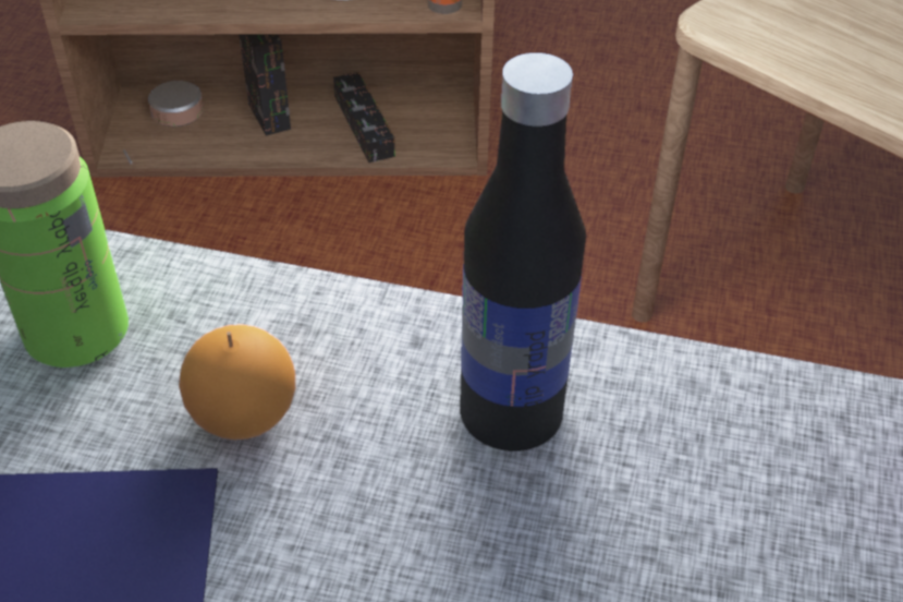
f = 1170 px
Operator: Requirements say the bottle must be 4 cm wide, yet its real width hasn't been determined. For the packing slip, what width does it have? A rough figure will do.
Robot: 6 cm.
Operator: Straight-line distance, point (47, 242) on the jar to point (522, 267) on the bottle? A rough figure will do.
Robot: 26 cm.
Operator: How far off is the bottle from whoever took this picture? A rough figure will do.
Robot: 55 cm.
